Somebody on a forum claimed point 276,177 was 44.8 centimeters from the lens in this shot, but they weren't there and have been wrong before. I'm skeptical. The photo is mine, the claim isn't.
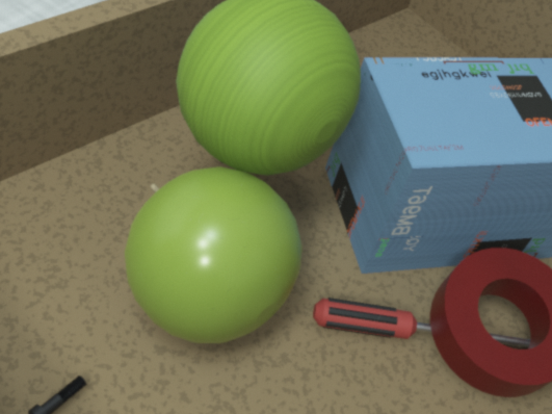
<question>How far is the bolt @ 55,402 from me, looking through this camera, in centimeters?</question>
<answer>It's roughly 28.2 centimeters from the lens.</answer>
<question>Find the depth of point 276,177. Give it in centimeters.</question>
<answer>Close to 38.3 centimeters.</answer>
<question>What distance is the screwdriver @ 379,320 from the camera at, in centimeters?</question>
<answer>Maybe 32.5 centimeters.</answer>
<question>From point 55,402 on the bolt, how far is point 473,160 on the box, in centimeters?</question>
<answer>It comes to 18.8 centimeters.</answer>
